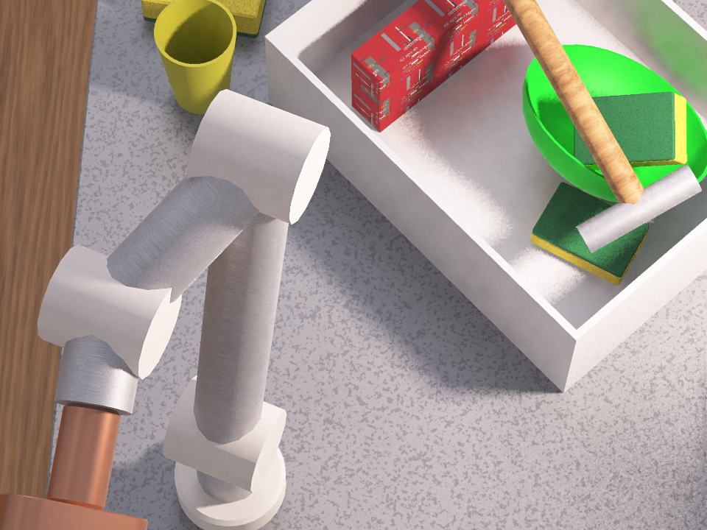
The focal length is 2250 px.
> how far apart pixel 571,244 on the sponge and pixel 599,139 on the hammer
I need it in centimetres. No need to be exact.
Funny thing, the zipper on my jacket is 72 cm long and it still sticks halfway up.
13
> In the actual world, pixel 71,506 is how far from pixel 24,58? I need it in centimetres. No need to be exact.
164
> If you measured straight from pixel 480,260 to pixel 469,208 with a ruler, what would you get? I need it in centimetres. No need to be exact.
13
